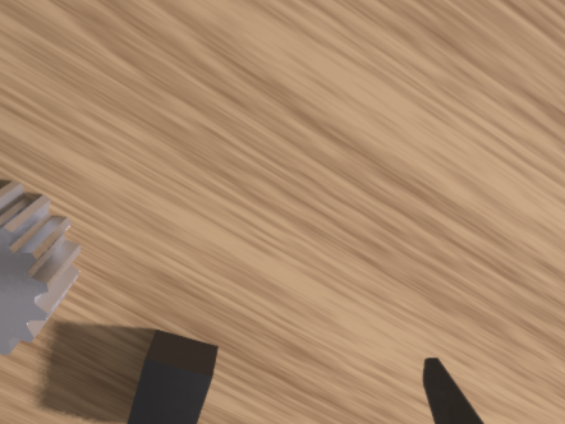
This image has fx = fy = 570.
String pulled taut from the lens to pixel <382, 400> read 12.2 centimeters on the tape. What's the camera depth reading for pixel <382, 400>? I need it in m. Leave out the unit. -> 0.122
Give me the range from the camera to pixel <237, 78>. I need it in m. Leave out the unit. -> 0.099
